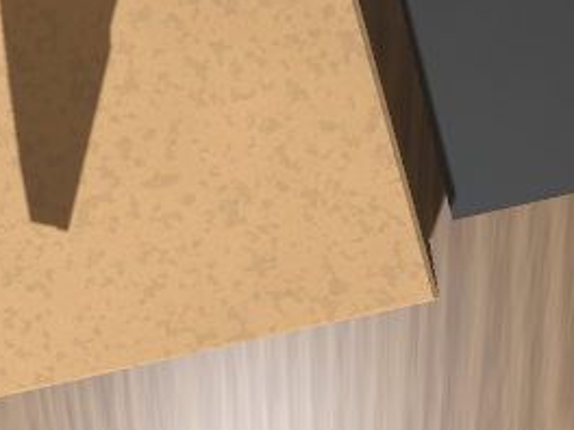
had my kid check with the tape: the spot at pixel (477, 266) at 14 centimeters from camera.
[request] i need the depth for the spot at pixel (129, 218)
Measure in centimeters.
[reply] 11.8 centimeters.
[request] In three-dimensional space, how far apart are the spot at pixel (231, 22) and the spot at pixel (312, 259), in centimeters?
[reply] 3.6 centimeters.
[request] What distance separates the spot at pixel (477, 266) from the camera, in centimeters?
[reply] 14 centimeters.
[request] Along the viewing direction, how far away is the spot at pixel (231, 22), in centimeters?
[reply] 10.7 centimeters.
